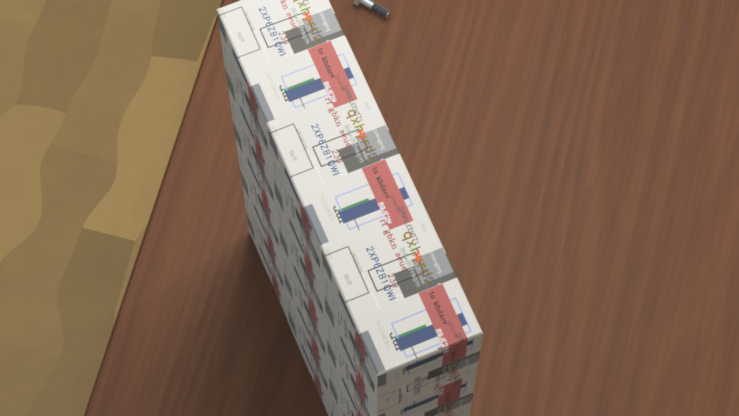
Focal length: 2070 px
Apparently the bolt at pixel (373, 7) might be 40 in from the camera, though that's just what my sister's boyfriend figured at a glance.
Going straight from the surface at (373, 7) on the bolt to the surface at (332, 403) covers 11 in.
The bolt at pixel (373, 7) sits 51 in from the camera.
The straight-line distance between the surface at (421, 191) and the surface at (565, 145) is 4 in.
